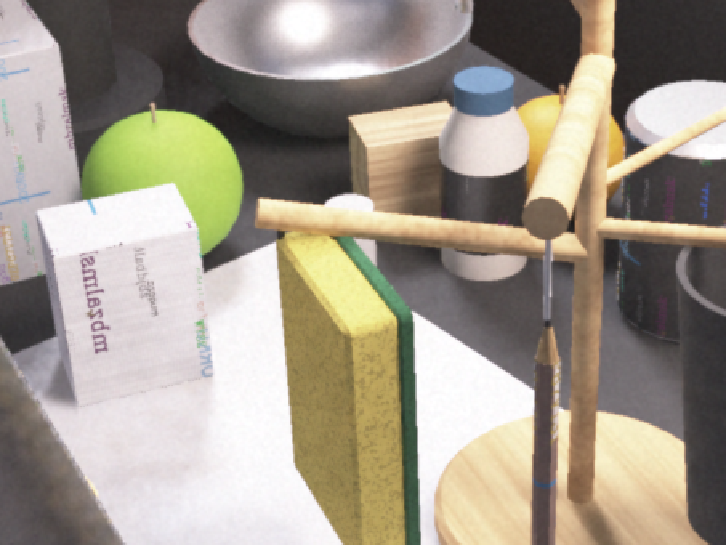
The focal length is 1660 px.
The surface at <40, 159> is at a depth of 85 centimeters.
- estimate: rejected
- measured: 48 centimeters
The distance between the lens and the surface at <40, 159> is 48 centimeters.
